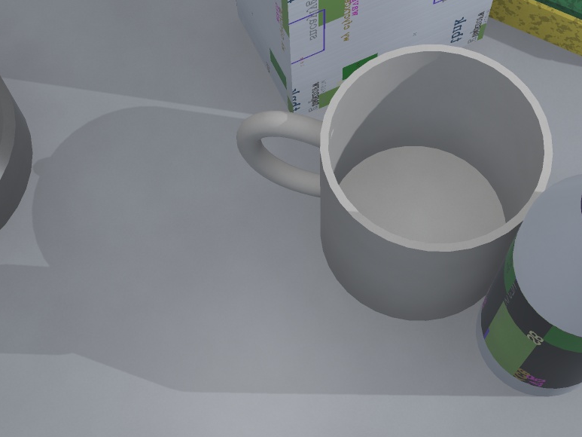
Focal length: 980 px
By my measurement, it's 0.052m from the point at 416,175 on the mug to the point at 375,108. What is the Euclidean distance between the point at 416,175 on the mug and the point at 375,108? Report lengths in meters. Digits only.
0.052
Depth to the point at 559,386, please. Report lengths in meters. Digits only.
0.404
